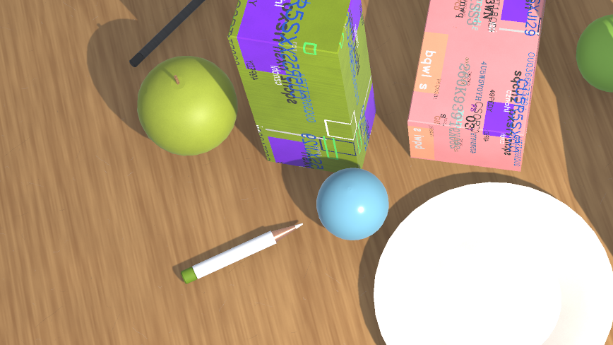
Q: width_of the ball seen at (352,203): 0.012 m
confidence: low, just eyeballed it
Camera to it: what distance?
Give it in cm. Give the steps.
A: Actual size ≈ 5.6 cm
Edge pixels: (327, 178), (378, 229)
Apparent size = sqrt((378 - 327)^2 + (229 - 178)^2) = 72 px
Focal length ≈ 1280 px
Depth = focal length * actual size / apparent size = 1280 * 5.6 / 72 = 99.6 cm
